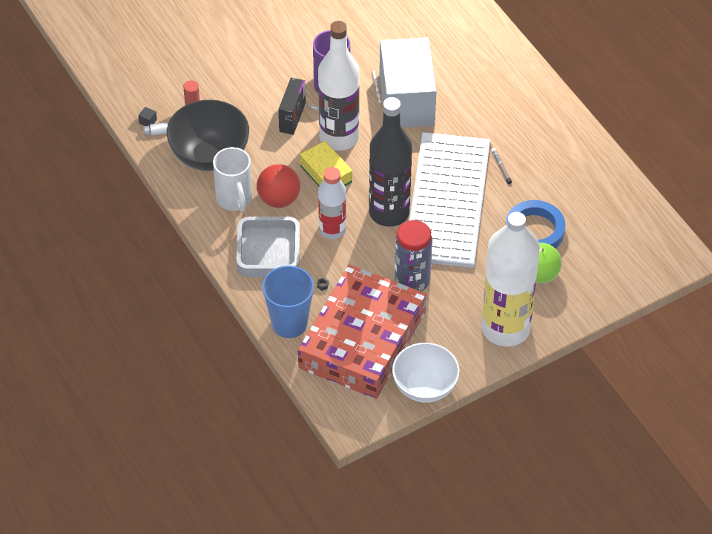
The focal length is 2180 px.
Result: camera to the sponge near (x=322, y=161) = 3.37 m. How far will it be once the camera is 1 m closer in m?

2.37 m

